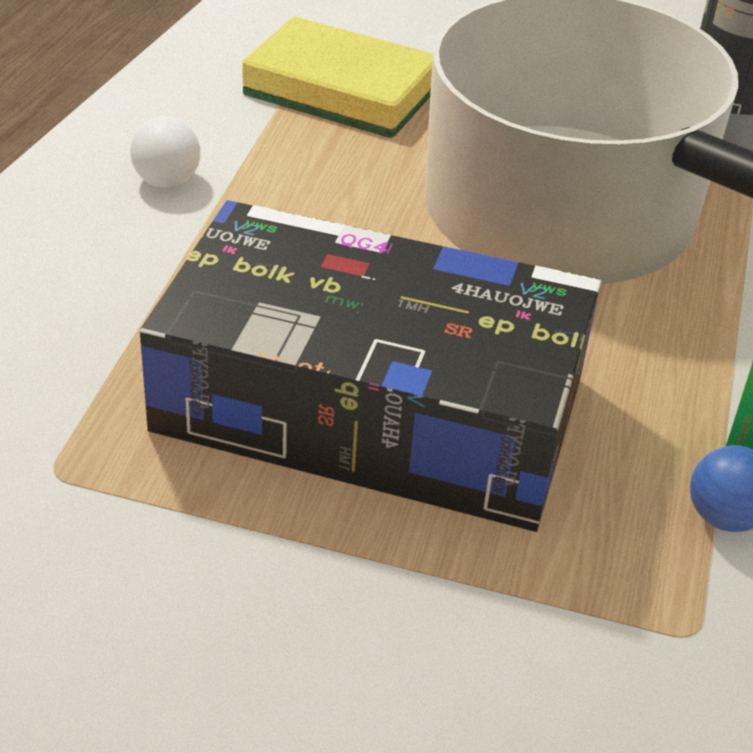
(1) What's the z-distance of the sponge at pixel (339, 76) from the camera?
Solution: About 0.892 meters
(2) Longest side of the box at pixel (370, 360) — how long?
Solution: About 0.199 meters
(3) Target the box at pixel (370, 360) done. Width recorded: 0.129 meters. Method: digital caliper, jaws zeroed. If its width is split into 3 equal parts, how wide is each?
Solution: 0.043 meters
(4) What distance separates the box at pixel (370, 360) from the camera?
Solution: About 0.624 meters
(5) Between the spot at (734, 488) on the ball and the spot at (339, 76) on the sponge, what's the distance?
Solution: About 0.408 meters
